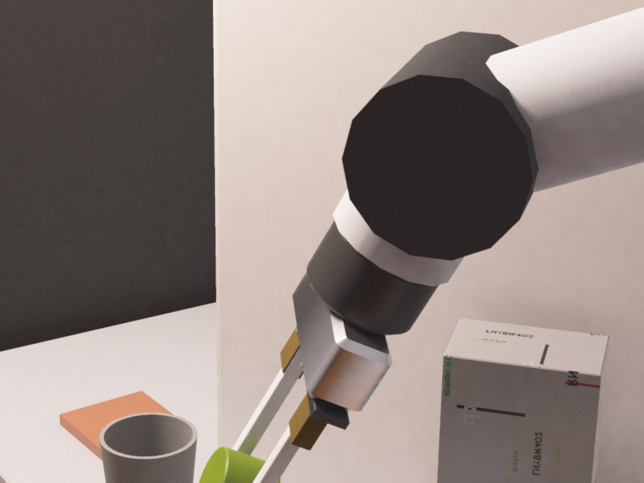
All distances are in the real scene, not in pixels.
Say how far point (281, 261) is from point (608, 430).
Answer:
0.259 m
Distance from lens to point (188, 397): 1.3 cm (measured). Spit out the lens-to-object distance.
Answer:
1.3 cm can't be right. It looks like about 1.252 m.
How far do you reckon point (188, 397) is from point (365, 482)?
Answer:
0.228 m
